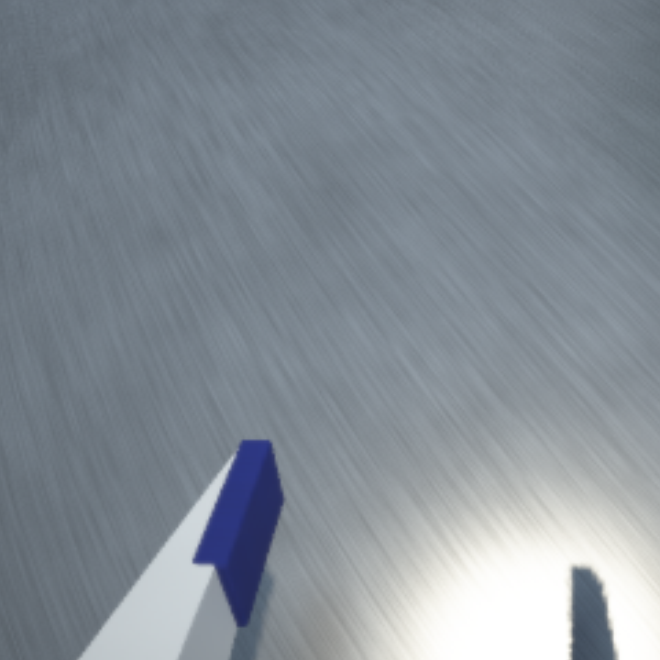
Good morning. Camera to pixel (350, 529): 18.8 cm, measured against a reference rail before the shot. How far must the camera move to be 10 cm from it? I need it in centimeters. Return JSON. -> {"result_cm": 8.8}
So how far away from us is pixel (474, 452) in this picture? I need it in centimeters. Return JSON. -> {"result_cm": 19.7}
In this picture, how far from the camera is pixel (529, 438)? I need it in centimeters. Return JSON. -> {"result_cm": 19.7}
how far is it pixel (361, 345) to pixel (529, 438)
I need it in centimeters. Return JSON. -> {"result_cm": 5.9}
